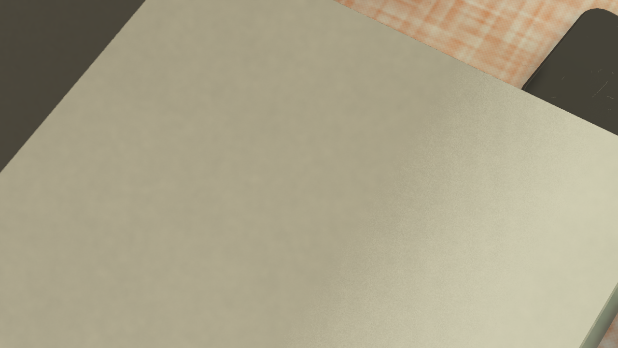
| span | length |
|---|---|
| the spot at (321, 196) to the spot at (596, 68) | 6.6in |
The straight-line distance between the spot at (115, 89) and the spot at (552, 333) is 8.8in.
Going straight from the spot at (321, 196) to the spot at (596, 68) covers 6.6in.
